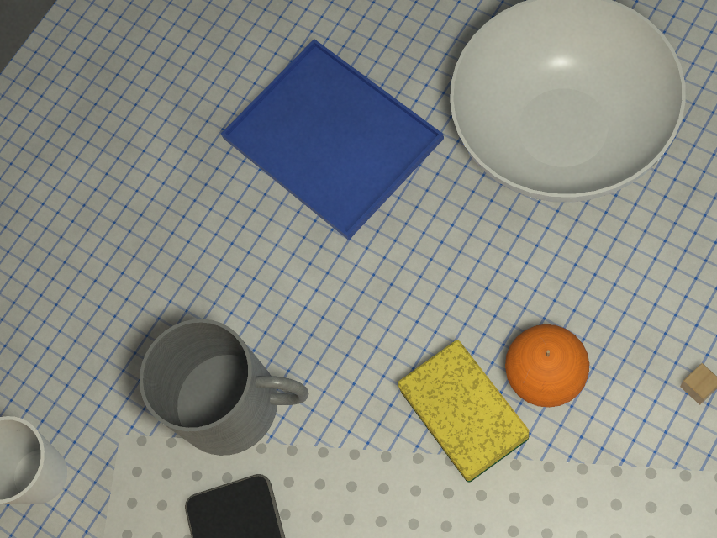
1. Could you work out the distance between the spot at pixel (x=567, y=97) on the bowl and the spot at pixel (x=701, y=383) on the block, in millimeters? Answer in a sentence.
That's roughly 291 millimetres.
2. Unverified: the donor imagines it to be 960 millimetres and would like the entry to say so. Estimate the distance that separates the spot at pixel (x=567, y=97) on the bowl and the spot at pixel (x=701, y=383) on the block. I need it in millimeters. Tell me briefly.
Looks like 291 millimetres.
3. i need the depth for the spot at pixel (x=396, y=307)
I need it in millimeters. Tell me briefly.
Roughly 960 millimetres from the viewpoint.
